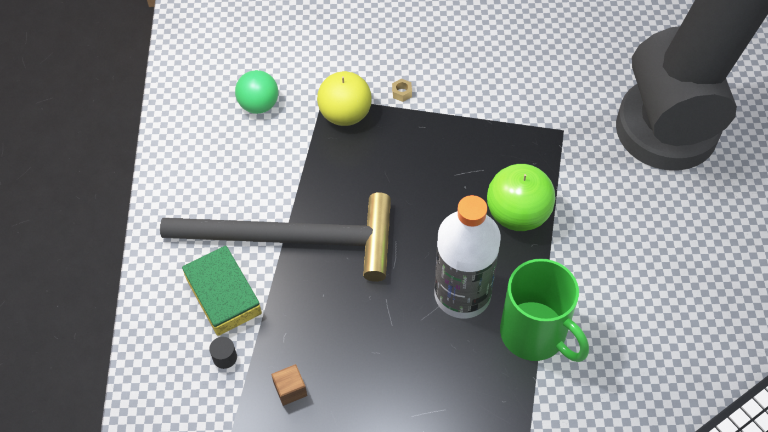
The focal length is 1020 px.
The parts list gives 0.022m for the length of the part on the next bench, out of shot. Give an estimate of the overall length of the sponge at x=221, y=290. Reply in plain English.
The overall length of the sponge at x=221, y=290 works out to 0.094m.

